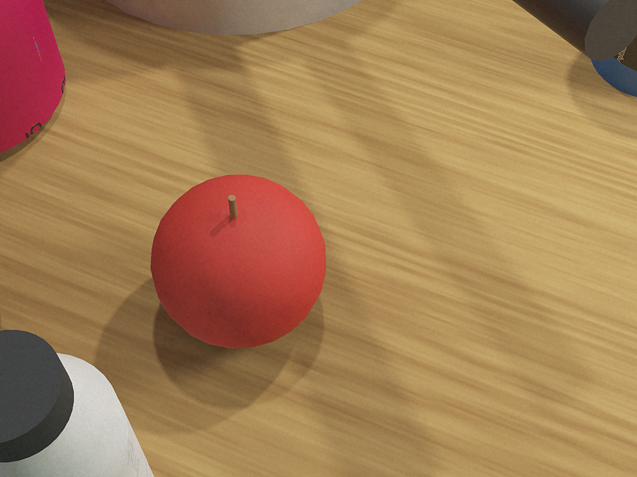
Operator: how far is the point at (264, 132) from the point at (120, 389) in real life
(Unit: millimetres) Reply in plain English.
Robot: Taking depth into account, the point at (120, 389) and the point at (264, 132) are 134 mm apart.
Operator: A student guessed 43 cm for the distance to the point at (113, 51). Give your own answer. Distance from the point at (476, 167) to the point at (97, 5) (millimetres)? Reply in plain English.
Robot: A string stretched from the point at (97, 5) to the point at (476, 167) would measure 207 mm.
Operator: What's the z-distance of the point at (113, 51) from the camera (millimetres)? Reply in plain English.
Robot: The point at (113, 51) is at a depth of 414 mm.
